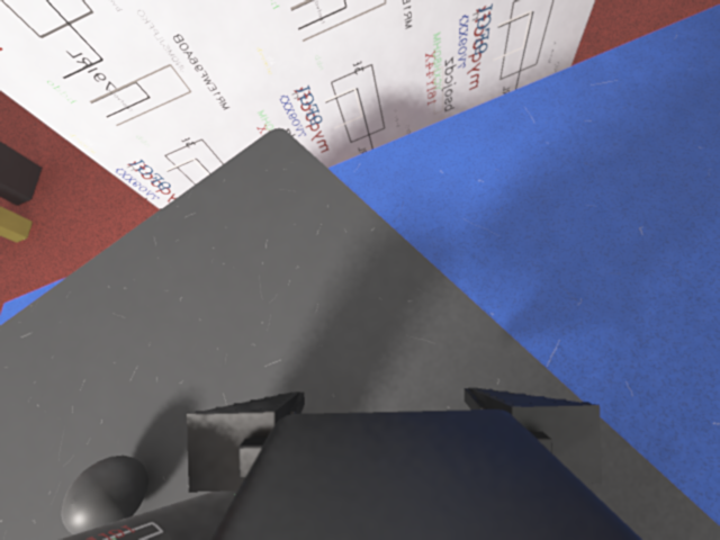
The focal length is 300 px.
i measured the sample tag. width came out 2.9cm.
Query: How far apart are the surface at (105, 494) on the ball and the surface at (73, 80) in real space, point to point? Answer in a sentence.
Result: The 3D distance between the surface at (105, 494) on the ball and the surface at (73, 80) comes to 52.4cm.
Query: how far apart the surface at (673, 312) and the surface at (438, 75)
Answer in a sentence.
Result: In the real scene, the surface at (673, 312) and the surface at (438, 75) are separated by 55cm, point to point.
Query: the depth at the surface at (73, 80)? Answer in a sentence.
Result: The distance between the lens and the surface at (73, 80) is 41.9cm.
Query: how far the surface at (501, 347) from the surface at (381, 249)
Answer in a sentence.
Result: A straight line from the surface at (501, 347) to the surface at (381, 249) would be 10.5cm long.
